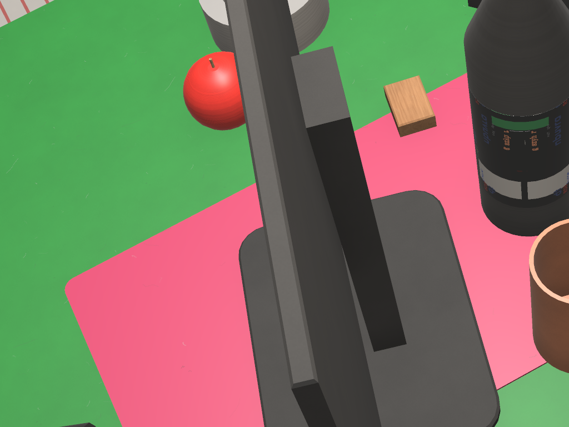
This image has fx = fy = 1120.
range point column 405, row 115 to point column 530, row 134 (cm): 19
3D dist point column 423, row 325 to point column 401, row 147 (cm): 17.8
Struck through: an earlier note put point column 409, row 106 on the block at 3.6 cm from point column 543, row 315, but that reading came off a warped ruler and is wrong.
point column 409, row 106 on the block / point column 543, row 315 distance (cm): 25.8
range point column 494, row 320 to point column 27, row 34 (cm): 56.8
